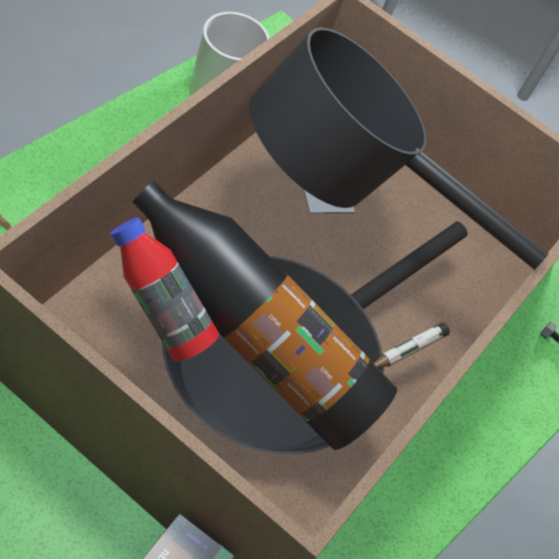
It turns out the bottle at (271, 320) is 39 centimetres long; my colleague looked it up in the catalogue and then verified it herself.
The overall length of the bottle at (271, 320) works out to 39 centimetres.
